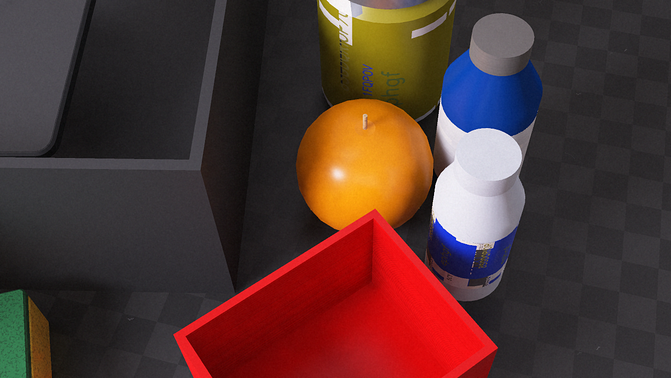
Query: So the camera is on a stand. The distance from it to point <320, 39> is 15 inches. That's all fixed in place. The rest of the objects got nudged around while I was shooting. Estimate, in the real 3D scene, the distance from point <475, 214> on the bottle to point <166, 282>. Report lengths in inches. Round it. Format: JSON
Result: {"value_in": 5}
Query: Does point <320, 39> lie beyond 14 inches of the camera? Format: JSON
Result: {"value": true}
